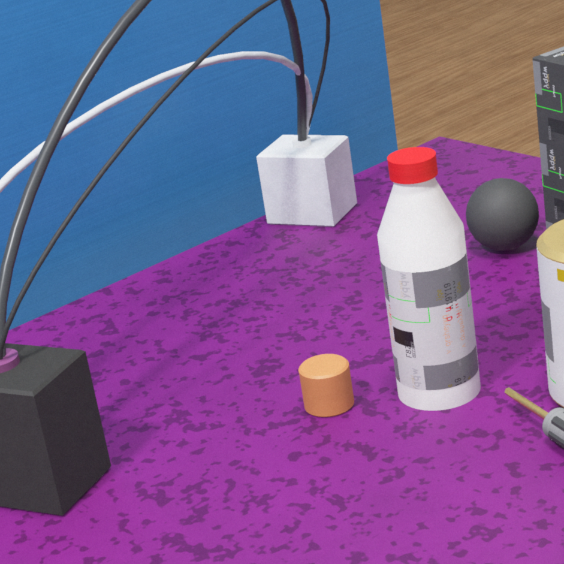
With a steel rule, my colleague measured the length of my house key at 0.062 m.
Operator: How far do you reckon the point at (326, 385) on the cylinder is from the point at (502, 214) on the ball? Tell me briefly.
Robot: About 0.255 m.
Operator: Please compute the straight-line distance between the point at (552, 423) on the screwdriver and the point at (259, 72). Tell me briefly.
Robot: About 0.588 m, straight-line.
